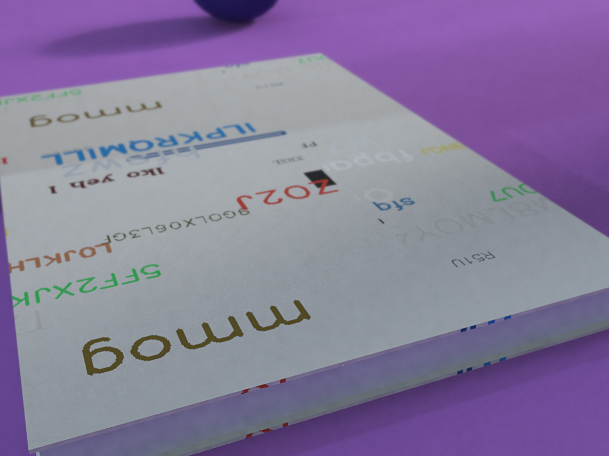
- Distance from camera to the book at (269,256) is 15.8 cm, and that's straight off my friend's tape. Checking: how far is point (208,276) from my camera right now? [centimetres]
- 15.2 cm from the camera.
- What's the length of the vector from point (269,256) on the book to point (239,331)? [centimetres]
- I get 2.6 cm.
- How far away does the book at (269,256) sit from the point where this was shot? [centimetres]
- No need to estimate: it's 15.8 cm.
